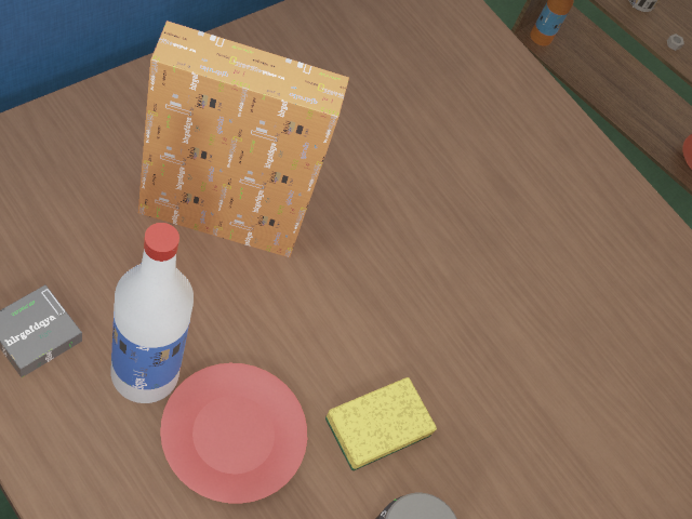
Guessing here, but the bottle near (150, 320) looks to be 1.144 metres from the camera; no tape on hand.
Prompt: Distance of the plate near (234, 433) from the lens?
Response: It's about 1.137 metres away.

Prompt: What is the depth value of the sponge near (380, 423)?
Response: Depth: 1.158 metres.

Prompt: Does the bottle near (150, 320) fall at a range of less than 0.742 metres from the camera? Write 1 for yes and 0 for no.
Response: 0

